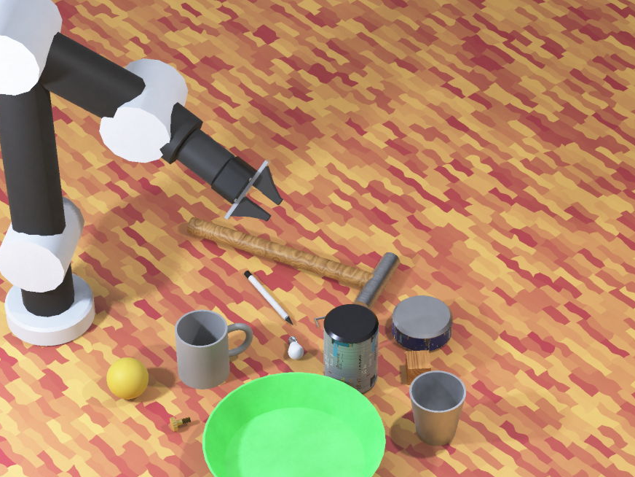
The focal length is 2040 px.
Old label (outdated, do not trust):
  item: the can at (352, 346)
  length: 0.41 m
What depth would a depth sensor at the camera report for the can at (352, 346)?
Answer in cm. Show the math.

True span ≈ 11.1 cm
Endpoints: (350, 304), (350, 386)
Span in the image = 386 − 304 = 82 px
Distance = focal length × true span ÷ span in the image = 2040 × 11.1 ÷ 82 = 276.1 cm
